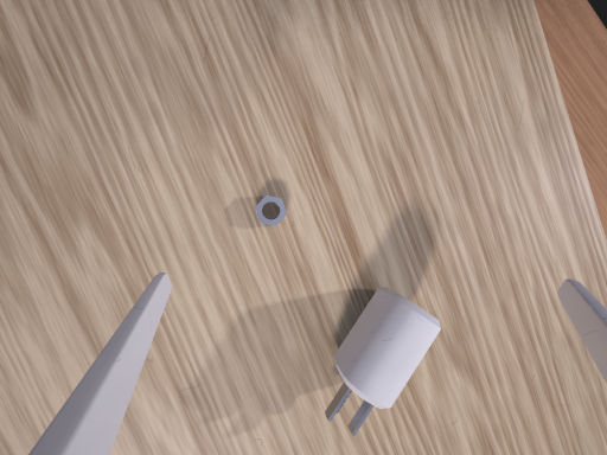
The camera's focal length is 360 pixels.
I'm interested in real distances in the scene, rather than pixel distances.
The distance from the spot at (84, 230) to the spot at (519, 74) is 22.5 centimeters.
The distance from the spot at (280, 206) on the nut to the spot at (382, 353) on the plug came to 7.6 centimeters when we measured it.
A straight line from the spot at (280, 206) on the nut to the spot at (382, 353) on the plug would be 7.6 centimeters long.
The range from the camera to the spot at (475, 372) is 19 centimeters.
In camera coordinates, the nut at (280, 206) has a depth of 16.3 centimeters.
